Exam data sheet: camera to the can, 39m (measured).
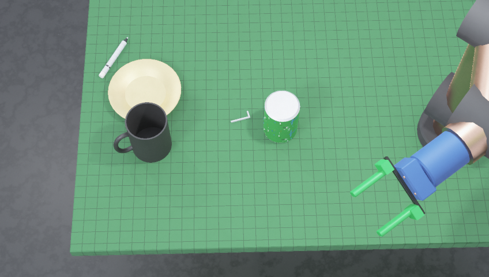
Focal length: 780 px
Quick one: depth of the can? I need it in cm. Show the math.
39m can't be right, so I'll go by the picture.
True size ≈ 7.1 cm
Opposite edges: (264, 116), (298, 117)
Apparent size = √((298 - 264)² + (117 - 116)²) = 34 px
Depth = focal length · true size / apparent size = 780 · 7.1 / 34 = 162.9 cm
